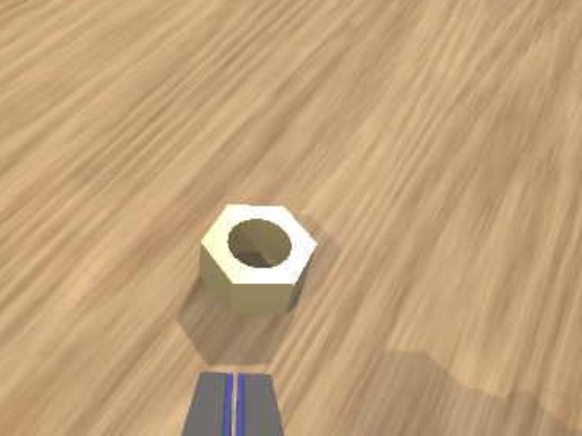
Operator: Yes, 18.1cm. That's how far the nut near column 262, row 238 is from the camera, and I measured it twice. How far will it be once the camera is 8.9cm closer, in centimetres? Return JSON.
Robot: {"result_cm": 9.2}
